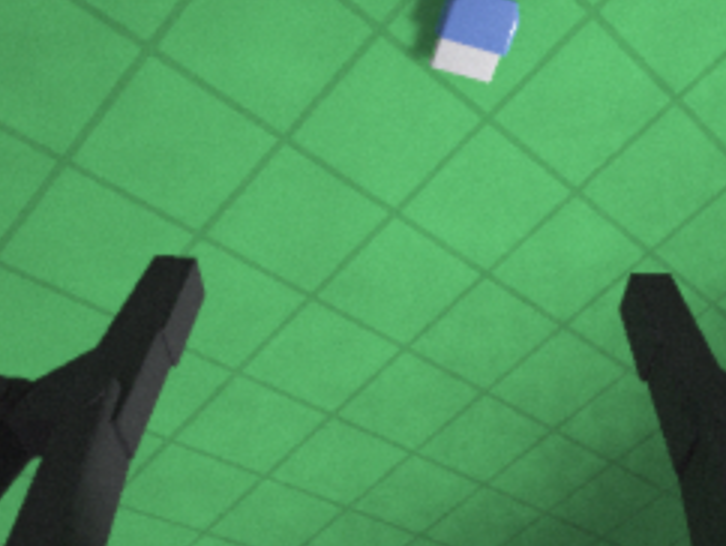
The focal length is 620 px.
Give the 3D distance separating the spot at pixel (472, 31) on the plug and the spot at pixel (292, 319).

15.7 centimetres

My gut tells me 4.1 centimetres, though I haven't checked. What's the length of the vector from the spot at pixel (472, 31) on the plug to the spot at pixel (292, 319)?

15.7 centimetres

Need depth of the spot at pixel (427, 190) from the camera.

25.9 centimetres

